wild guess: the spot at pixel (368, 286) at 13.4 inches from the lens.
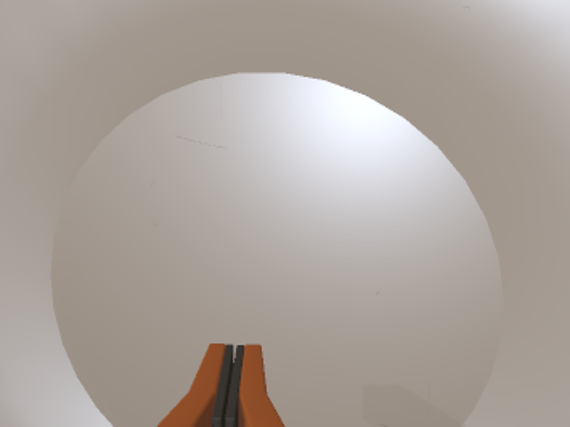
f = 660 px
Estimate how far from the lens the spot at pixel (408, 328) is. approximately 8 inches
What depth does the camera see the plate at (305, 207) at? approximately 7.8 inches
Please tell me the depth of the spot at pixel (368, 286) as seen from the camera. approximately 8 inches
